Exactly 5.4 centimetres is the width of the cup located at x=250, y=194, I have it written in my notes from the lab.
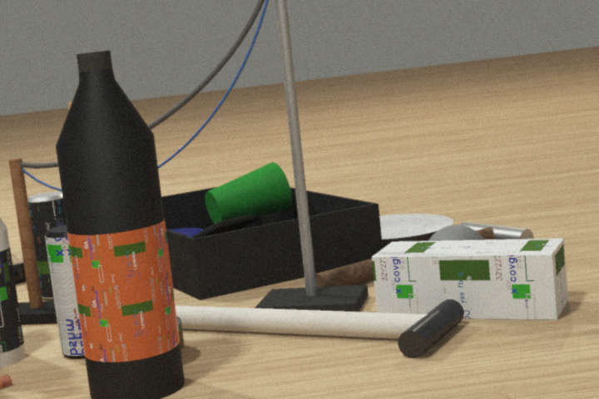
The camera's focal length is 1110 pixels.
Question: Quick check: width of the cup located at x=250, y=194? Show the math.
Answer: Real size: about 5.4 cm (your figure)
Answer: 5.4 cm
